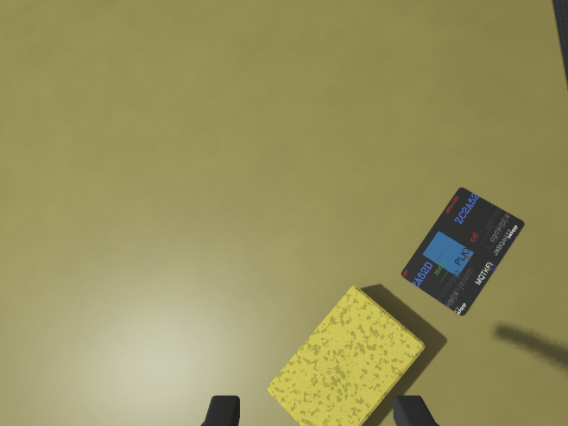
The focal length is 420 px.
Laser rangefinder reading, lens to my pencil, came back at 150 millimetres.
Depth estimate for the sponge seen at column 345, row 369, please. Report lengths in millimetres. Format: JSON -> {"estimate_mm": 289}
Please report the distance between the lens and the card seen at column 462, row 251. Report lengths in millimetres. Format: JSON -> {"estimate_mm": 319}
